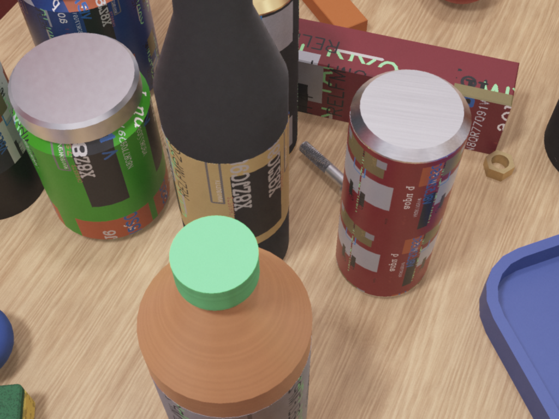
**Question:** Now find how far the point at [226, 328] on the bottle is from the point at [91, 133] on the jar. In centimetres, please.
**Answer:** 15.1cm

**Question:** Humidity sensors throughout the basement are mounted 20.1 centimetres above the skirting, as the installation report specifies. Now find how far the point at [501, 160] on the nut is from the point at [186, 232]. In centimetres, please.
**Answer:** 27.9cm

